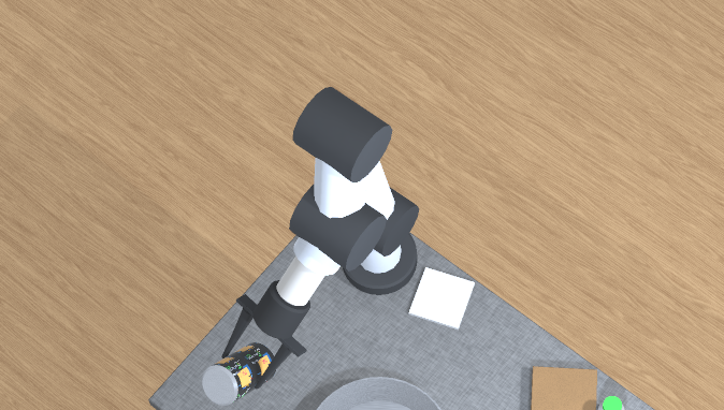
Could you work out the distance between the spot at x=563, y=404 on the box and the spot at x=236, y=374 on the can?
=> About 1.8 ft, straight-line.
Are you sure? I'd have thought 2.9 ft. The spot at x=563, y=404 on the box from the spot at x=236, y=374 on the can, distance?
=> Around 1.8 ft, point to point.
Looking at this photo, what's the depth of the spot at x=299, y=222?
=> Approximately 9.5 ft.
